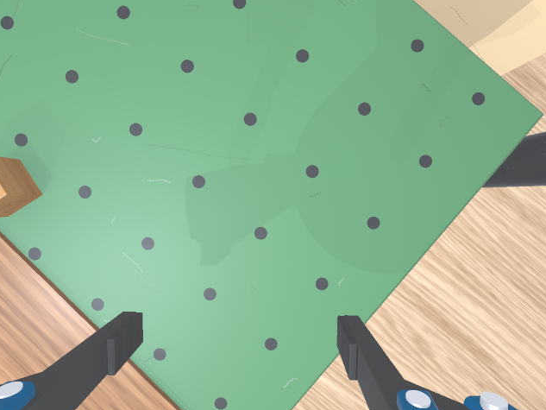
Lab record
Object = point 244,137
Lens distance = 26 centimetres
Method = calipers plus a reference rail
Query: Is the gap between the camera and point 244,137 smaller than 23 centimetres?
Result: no
